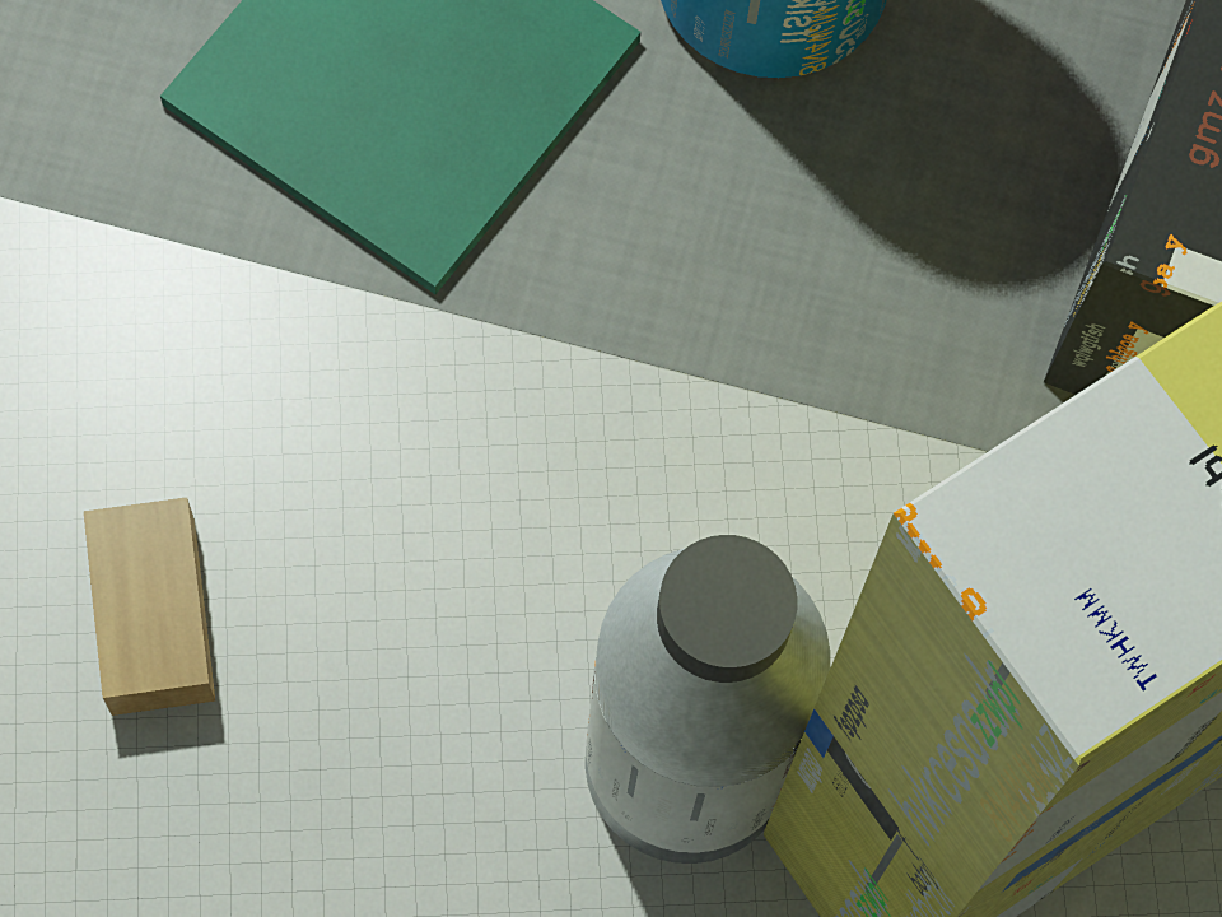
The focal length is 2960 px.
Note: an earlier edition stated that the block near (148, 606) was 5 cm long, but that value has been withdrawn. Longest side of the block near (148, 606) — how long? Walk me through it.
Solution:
Depth: about 78.8 cm
Edges: (136, 505), (160, 709)
Apparent size = sqrt((160 - 136)^2 + (709 - 505)^2) = 205 px
True size = depth * apparent size / focal length = 78.8 * 205 / 2960 = 5.5 cm
